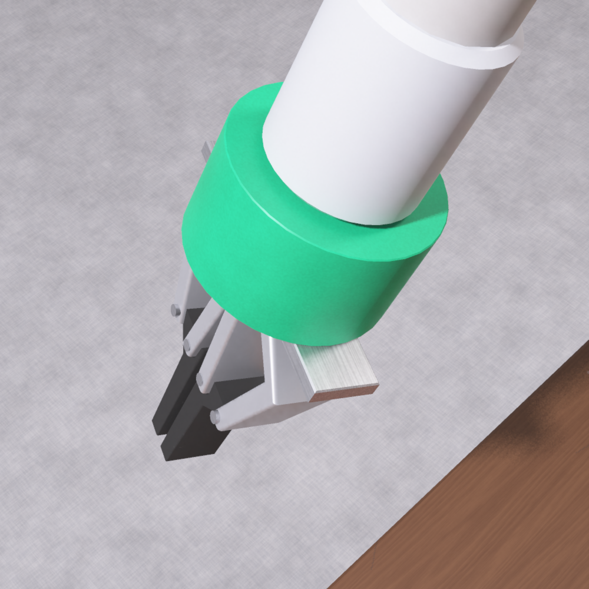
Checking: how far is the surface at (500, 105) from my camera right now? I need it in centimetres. approximately 193.1 cm
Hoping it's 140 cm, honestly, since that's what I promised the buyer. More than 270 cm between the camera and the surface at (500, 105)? no
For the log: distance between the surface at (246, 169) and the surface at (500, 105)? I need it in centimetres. approximately 170.4 cm
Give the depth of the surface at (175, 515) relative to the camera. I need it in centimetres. approximately 152.8 cm
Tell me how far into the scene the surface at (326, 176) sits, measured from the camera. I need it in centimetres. approximately 28.5 cm
